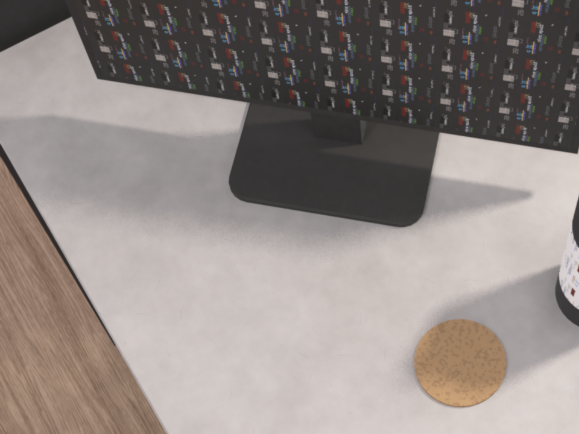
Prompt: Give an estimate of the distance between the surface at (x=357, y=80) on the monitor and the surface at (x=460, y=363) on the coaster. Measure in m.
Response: 0.31 metres

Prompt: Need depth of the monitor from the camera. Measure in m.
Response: 1.26 metres

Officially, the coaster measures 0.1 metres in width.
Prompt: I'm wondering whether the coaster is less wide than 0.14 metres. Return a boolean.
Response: True

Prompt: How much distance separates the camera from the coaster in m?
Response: 1.36 metres

